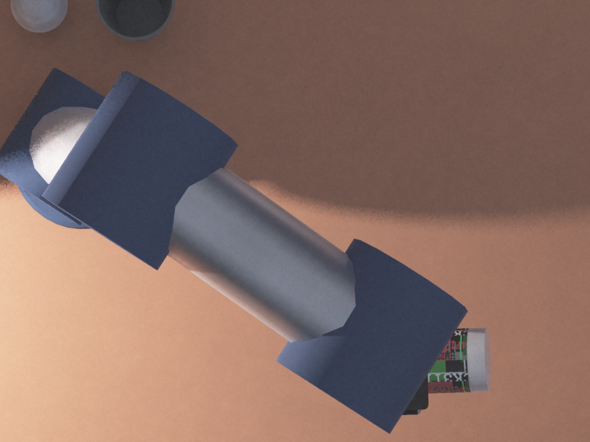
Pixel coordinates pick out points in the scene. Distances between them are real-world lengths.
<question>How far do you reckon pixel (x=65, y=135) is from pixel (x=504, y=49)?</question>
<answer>0.6 metres</answer>
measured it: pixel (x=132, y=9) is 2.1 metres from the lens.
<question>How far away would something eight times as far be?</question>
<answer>16.8 metres</answer>
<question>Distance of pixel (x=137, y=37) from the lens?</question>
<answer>2.01 metres</answer>
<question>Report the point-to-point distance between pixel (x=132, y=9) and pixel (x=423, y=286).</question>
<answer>0.69 metres</answer>
